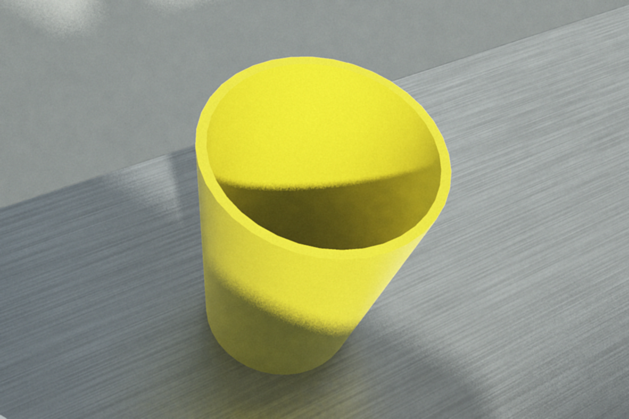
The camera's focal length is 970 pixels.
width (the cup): 7 centimetres.
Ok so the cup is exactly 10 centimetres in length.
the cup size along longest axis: 10 centimetres.
